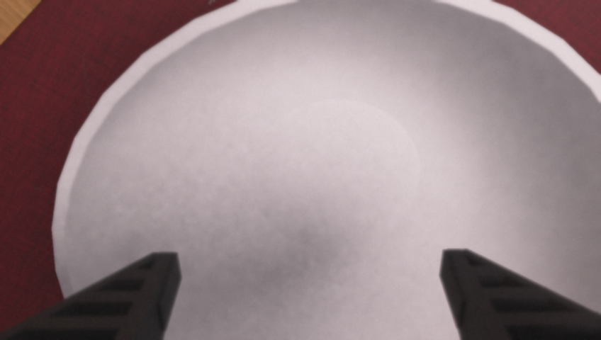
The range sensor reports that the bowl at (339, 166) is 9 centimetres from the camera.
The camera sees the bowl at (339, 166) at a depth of 9 centimetres.
